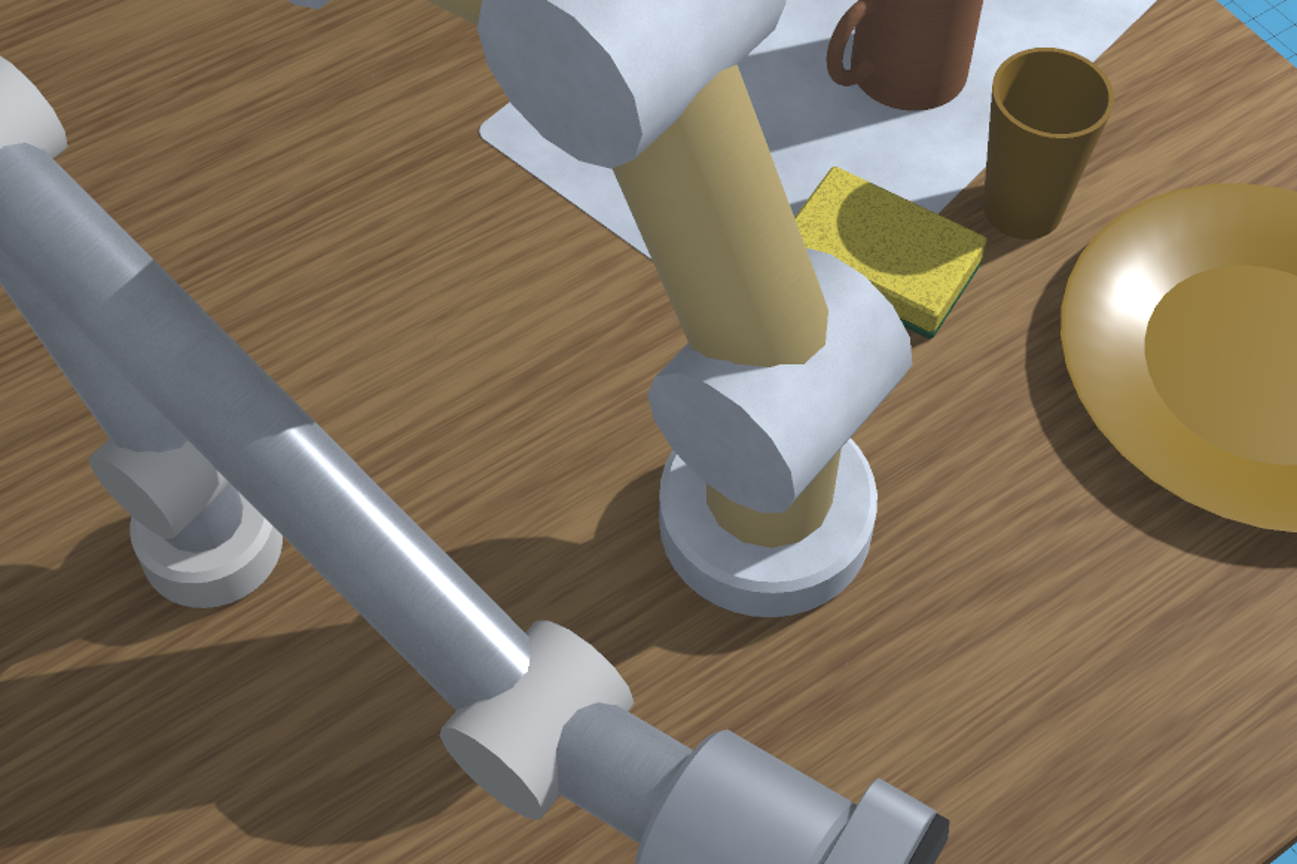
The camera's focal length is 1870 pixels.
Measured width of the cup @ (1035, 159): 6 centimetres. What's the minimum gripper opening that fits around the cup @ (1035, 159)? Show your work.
Actual size ≈ 6.0 cm (as stated)
There's nothing to calculate: the width is 6.0 cm.
